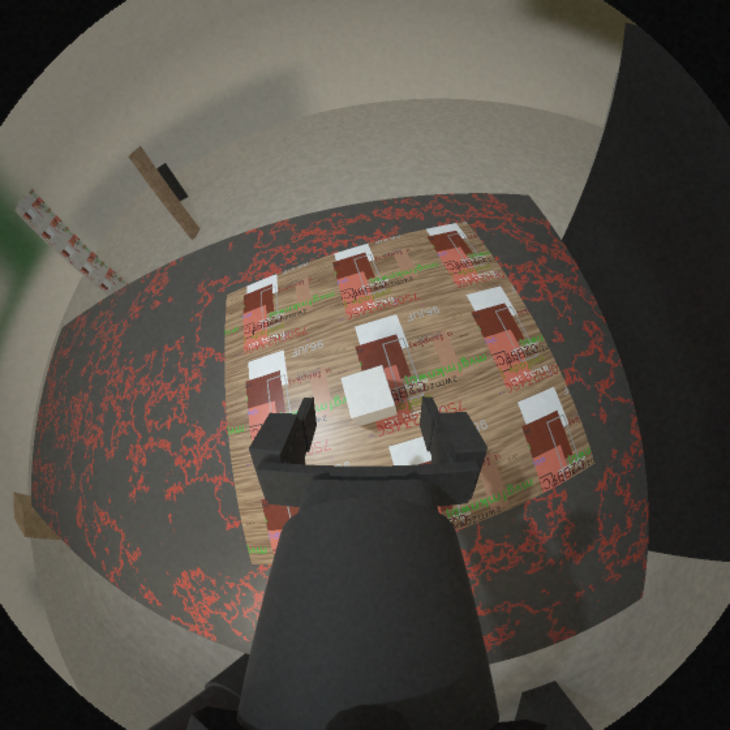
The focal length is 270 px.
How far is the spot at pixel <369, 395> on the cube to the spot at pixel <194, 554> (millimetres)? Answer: About 327 millimeters
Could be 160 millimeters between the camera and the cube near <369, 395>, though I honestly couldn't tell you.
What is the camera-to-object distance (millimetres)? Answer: About 258 millimeters
